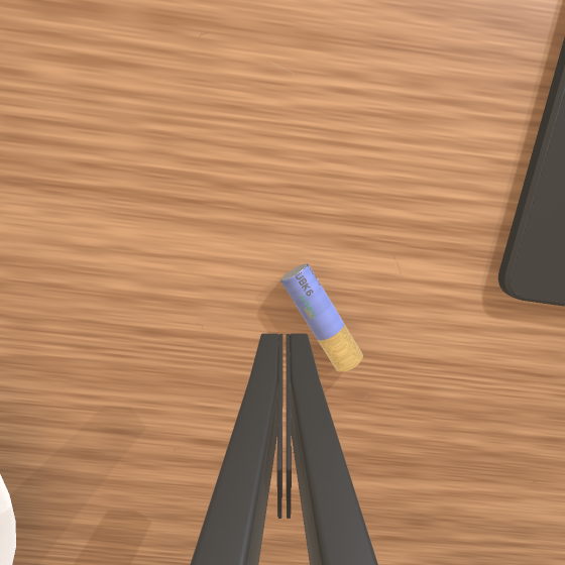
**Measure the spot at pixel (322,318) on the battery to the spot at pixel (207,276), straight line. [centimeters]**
5.5 centimetres.

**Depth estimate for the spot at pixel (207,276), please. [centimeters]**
17.1 centimetres.

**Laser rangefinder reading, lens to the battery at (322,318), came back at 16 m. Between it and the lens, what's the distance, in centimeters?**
That 16 m doesn't fit this picture. I'd estimate 16.2 centimetres.

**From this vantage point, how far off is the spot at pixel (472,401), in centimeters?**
18.8 centimetres.

